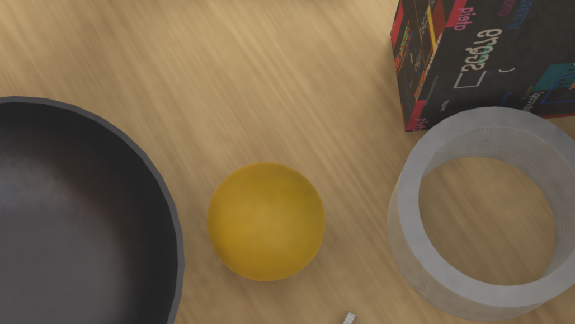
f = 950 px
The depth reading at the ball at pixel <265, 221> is 42.6 cm.
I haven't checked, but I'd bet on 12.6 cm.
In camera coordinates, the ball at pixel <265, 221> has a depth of 42.6 cm.
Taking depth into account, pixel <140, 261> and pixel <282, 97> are 11.6 cm apart.
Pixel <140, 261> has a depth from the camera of 46.1 cm.
